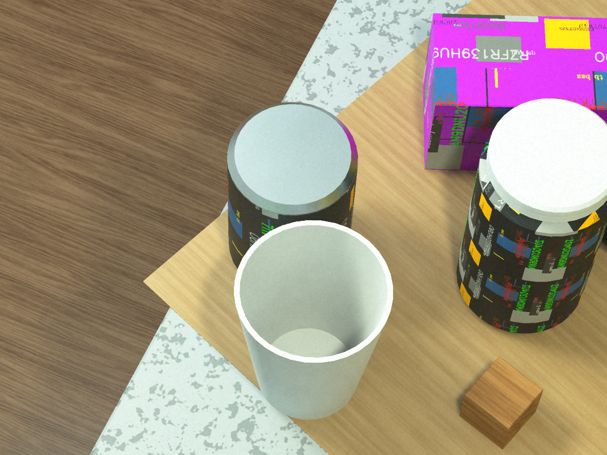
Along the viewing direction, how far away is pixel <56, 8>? 200.5 cm or so.
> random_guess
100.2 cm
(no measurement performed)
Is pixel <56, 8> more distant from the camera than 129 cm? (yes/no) Yes.
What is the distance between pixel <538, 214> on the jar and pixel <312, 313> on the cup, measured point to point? About 17.1 cm, straight-line.
